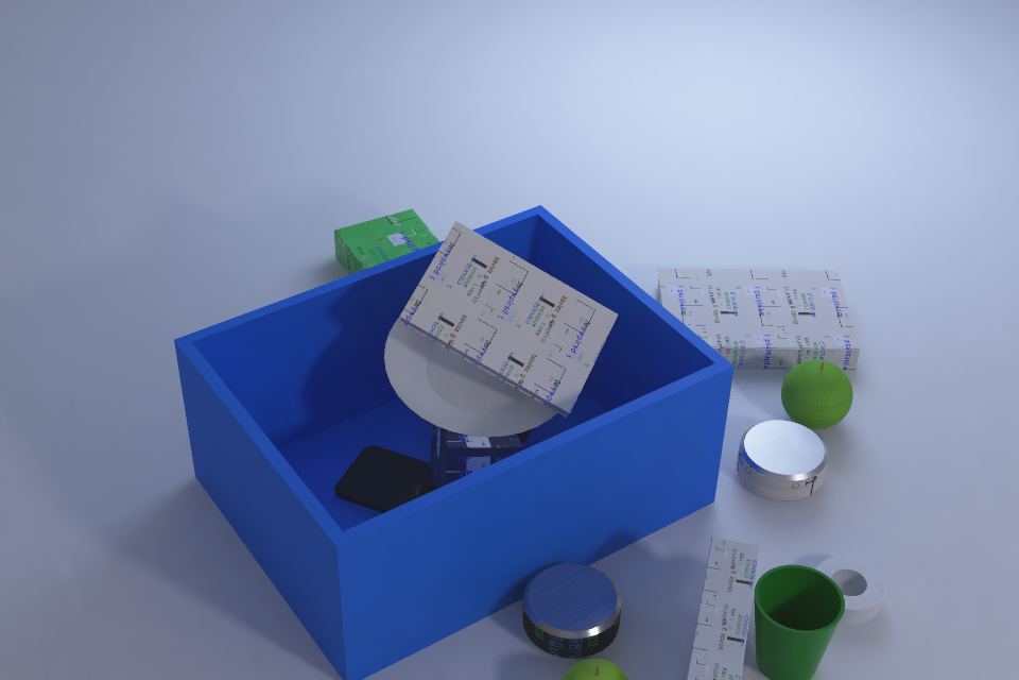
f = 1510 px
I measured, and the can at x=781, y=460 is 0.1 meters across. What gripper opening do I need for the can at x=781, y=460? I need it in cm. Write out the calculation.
True size ≈ 10.0 cm, as given
So the width is 10.0 cm.
